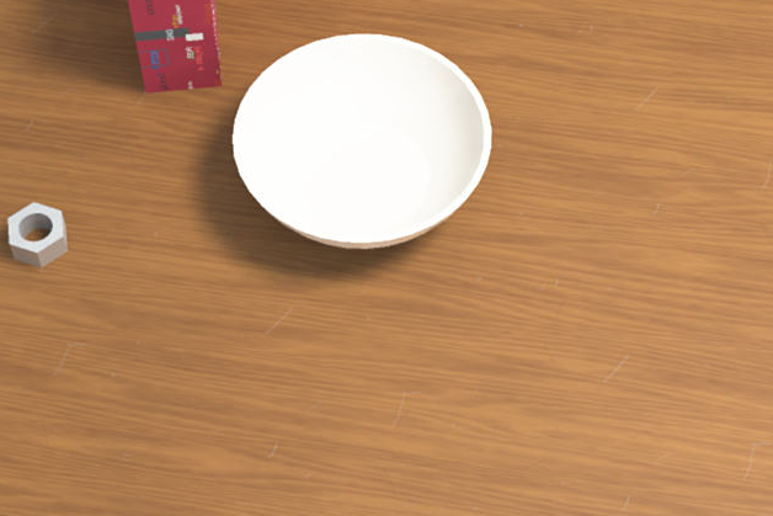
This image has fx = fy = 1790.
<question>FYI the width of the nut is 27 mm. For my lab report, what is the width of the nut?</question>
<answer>27 mm</answer>
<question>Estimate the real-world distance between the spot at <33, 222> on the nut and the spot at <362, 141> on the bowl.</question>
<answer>167 mm</answer>
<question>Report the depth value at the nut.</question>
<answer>873 mm</answer>
